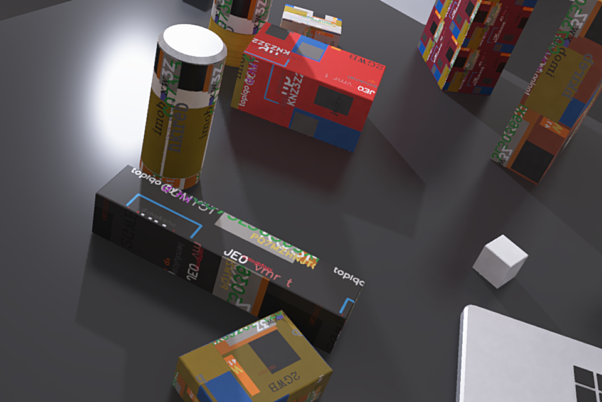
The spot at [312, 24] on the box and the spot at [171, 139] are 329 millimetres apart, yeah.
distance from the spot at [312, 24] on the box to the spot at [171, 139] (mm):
329
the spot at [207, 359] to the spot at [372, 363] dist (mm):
136
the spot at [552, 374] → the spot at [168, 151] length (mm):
347
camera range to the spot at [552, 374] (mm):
570
